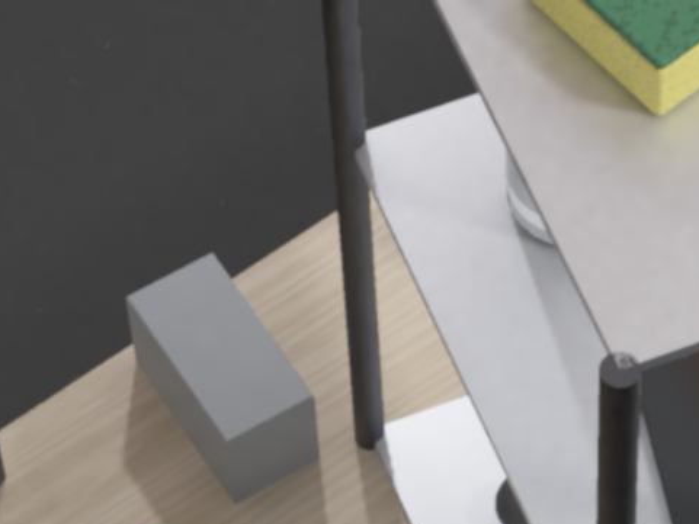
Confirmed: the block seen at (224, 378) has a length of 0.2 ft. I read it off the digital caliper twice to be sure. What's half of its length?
0.1 ft.

